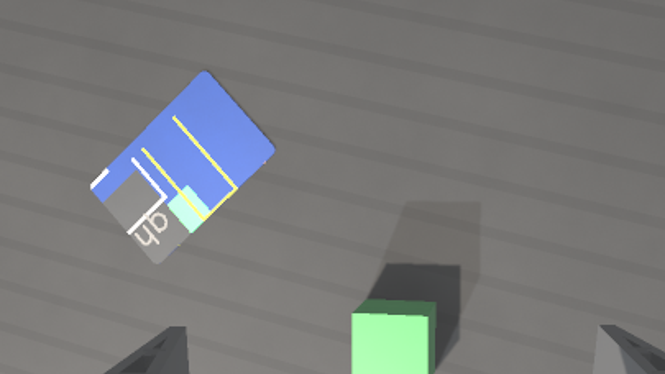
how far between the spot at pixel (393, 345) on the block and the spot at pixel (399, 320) 0.4 inches.
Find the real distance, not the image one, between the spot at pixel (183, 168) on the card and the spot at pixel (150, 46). 2.4 inches.
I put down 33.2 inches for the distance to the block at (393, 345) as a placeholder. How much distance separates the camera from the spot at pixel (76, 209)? 16.2 inches.
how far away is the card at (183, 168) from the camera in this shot 15.6 inches.
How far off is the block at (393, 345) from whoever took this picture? 13.6 inches.
